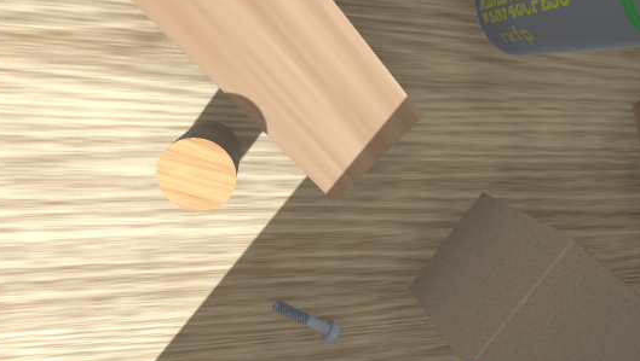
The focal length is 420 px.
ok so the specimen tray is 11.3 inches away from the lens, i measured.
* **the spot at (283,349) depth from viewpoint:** 8.7 inches
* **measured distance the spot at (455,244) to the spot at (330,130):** 3.9 inches
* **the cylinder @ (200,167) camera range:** 5.6 inches
